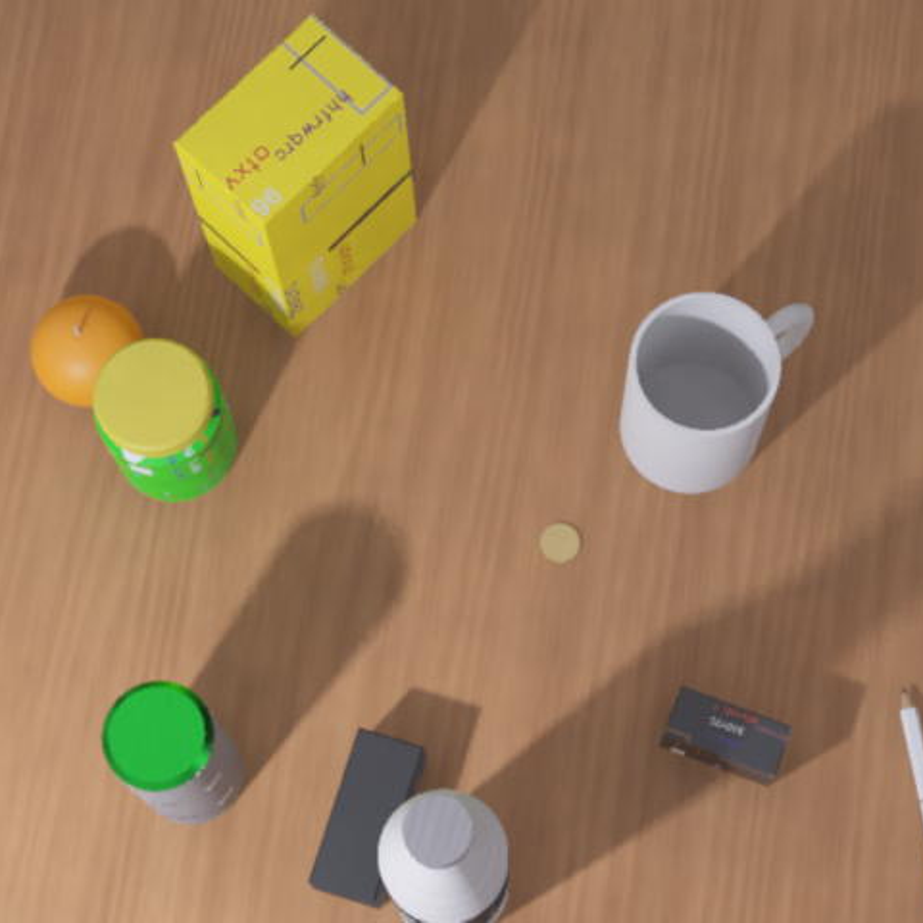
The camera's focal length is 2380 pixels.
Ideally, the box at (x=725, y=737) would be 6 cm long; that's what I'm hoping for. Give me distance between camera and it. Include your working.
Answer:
Real size ≈ 6.1 cm
Edges: (669, 715), (781, 757)
Apparent size = √((781 - 669)² + (757 - 715)²) = 120 px
Depth = focal length × real size / apparent size = 2380 × 6.1 / 120 = 121.0 cm
